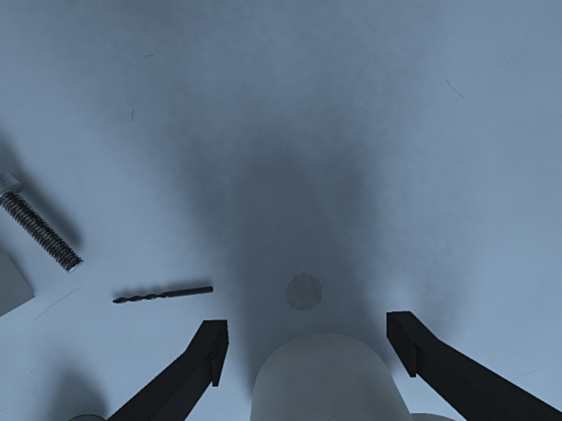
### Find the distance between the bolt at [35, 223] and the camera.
approximately 7 inches

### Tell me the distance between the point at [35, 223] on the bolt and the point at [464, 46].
approximately 9.1 inches

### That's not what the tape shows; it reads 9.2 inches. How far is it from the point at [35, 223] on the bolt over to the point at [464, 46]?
9.2 inches

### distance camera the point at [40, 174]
approximately 7.4 inches

